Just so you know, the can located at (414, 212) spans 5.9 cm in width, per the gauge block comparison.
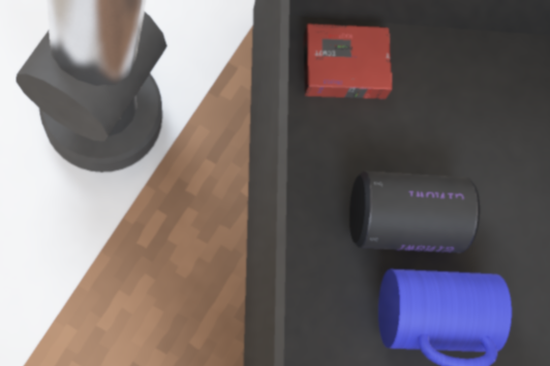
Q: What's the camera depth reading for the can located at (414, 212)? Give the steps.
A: True size = 5.9 cm (given)
Edge pixels: (412, 249), (416, 174)
Apparent size = √((416 - 412)² + (249 - 174)²) = 75 px
Focal length ≈ 780 px
Depth = focal length · true size / apparent size = 780 · 5.9 / 75 = 61.4 cm
